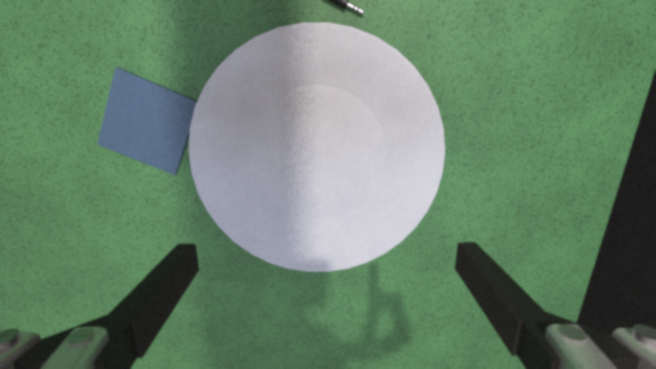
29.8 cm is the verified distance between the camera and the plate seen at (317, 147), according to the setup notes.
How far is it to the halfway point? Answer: 14.9 cm
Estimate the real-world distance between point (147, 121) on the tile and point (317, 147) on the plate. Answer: about 14.4 cm
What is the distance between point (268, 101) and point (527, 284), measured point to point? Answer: about 30.9 cm
